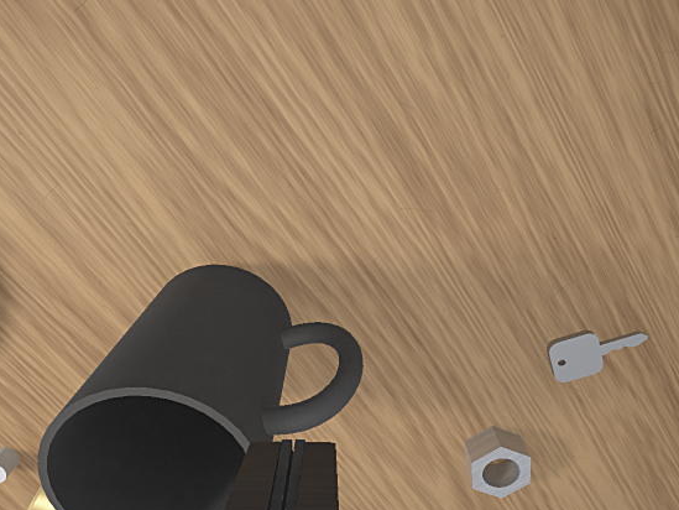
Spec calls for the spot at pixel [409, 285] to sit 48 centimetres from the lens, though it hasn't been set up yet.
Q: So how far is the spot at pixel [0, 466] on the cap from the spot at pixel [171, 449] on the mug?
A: About 13.1 centimetres.
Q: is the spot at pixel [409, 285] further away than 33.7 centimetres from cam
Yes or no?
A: No.
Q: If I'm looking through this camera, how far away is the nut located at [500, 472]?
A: About 27.9 centimetres.
